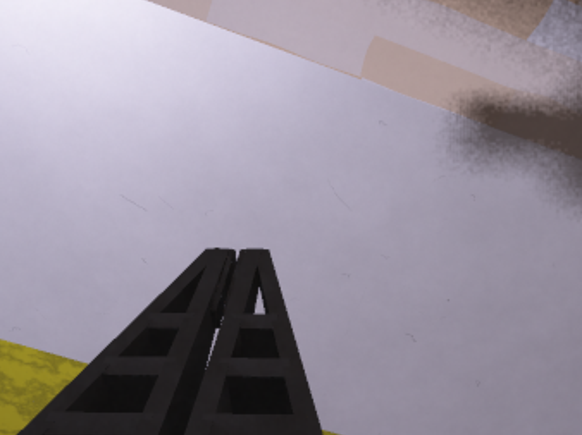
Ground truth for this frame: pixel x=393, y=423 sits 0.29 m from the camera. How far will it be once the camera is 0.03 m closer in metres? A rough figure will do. 0.26 m
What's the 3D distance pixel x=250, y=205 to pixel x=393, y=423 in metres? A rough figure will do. 0.16 m
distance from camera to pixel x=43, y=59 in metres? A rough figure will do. 0.18 m
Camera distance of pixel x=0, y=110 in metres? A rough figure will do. 0.2 m
